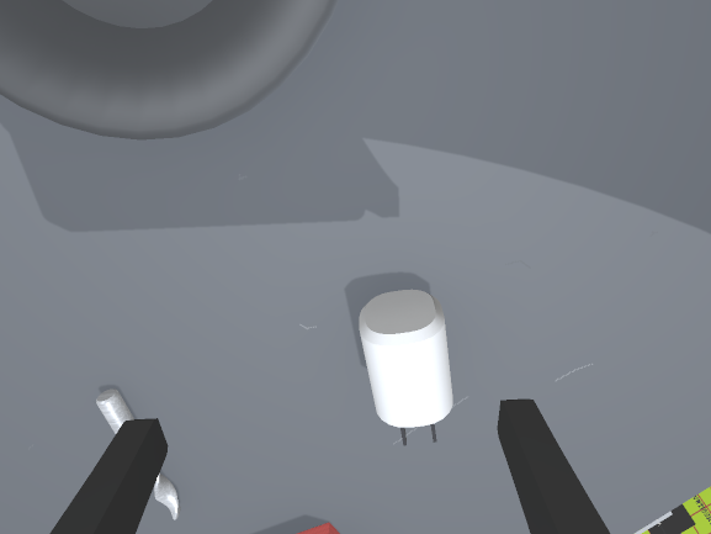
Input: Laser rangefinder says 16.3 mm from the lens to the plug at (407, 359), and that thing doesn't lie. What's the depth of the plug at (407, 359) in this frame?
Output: It looks closer to 16.3 cm, so I'd double-check that 16.3 mm.
